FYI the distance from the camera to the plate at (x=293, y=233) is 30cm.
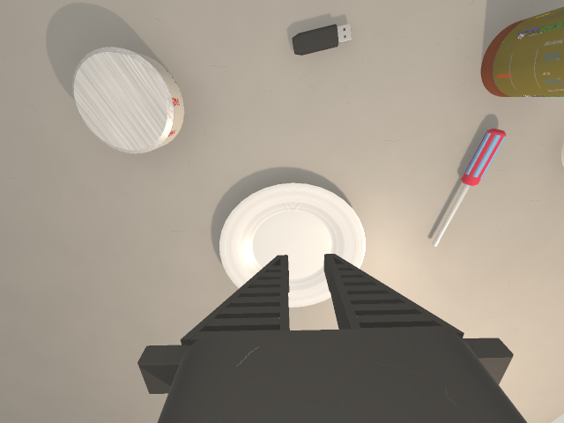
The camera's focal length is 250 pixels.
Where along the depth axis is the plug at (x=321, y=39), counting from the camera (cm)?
21.6cm.
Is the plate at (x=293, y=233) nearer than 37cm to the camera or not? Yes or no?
Yes.
